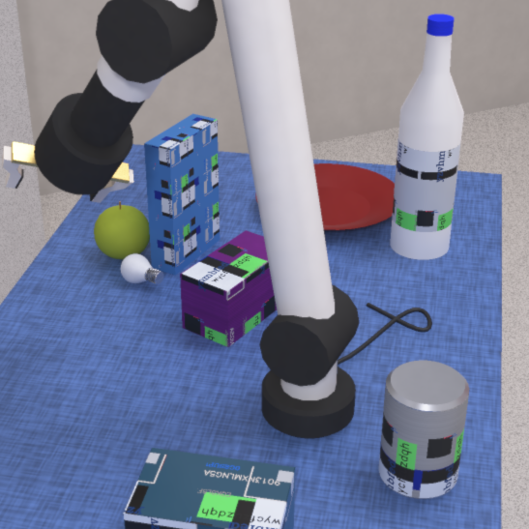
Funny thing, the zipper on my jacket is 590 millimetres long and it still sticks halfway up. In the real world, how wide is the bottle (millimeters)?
74

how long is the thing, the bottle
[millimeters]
306

